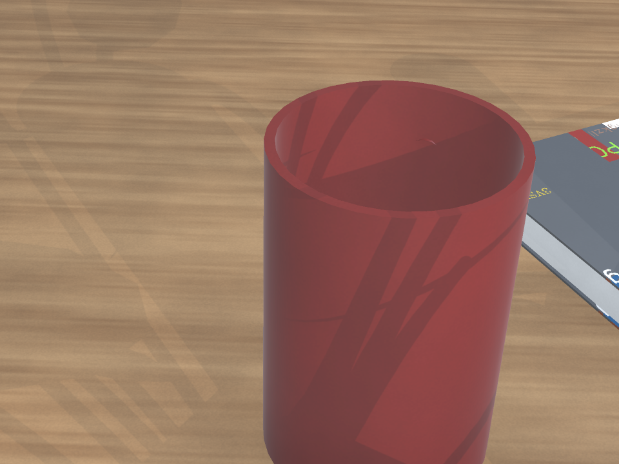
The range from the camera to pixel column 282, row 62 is 57.6 cm.
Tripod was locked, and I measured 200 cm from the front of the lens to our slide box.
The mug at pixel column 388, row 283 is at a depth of 27.8 cm.
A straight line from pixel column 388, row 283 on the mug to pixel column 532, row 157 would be 5.3 cm long.
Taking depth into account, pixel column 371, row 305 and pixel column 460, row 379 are 4 cm apart.
